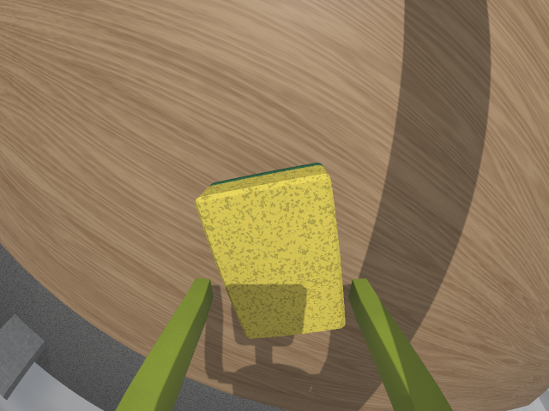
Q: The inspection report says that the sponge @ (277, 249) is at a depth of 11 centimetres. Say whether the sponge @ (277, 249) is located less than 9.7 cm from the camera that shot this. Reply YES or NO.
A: NO
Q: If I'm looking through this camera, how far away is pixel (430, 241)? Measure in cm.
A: 13.3 cm.
